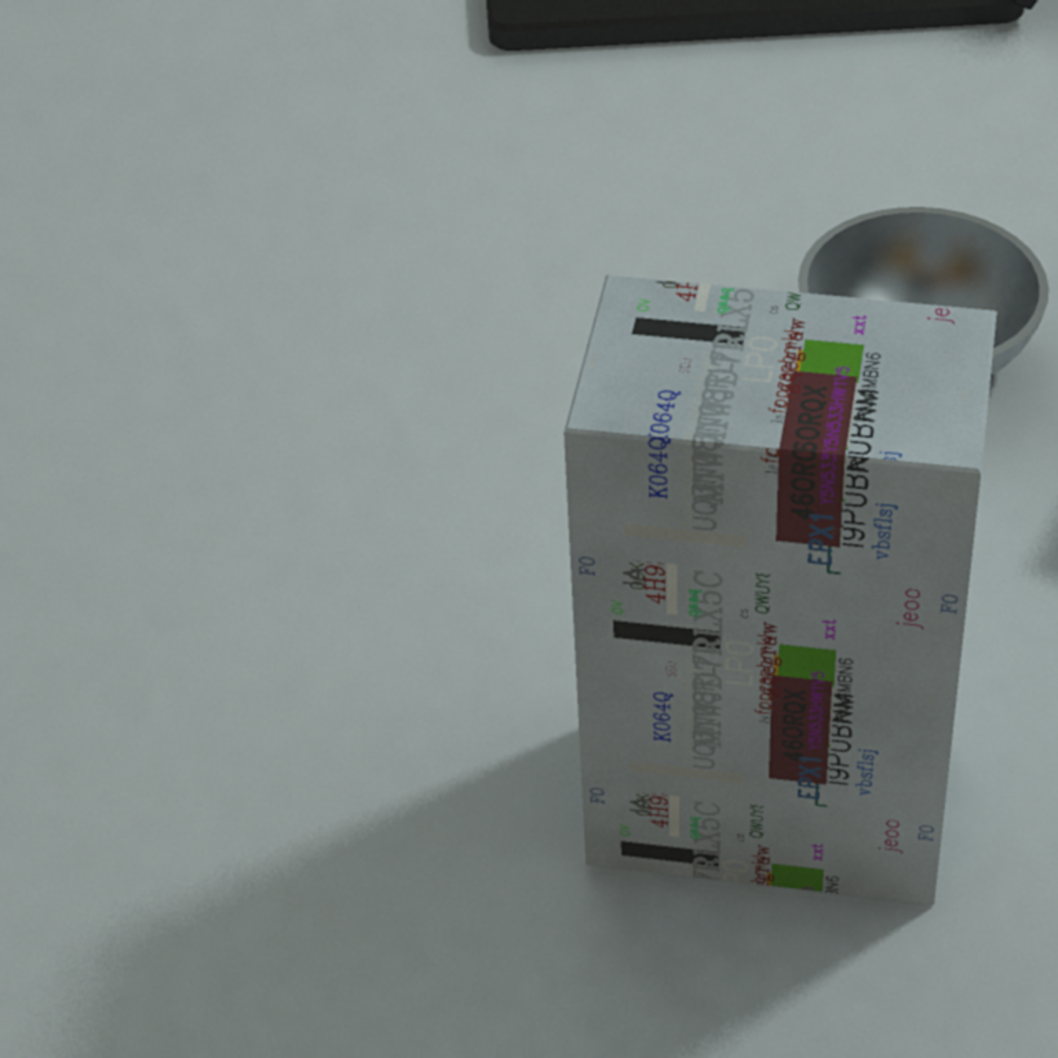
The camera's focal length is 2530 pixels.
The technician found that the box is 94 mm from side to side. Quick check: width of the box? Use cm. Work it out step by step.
Physical size ≈ 9.4 cm (given)
So the width is 9.4 cm.
